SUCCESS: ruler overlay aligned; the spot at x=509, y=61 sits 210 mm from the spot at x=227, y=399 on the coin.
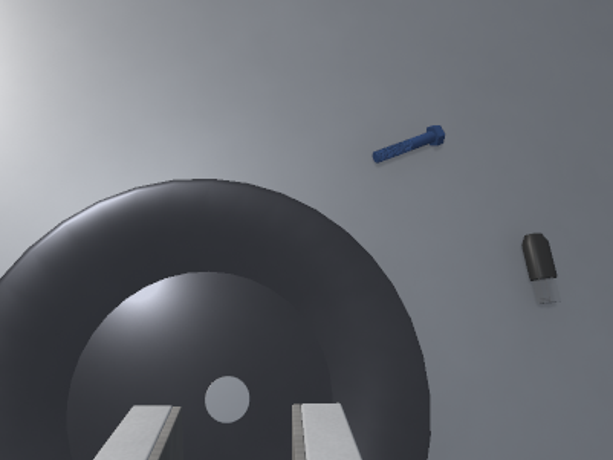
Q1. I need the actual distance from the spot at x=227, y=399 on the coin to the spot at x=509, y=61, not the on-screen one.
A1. 210 mm.

